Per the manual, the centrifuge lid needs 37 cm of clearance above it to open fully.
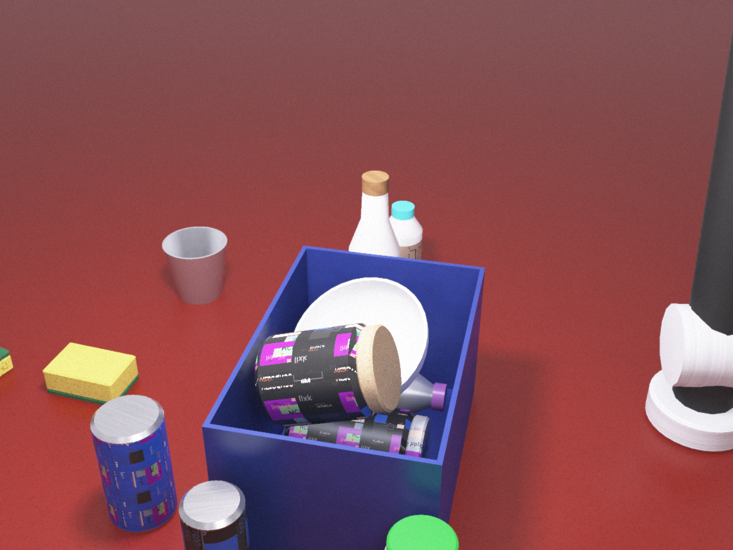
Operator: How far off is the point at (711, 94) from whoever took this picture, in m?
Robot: 1.842 meters
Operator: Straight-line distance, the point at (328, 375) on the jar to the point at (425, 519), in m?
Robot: 0.146 meters
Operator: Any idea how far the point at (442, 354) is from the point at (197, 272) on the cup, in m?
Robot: 0.345 meters
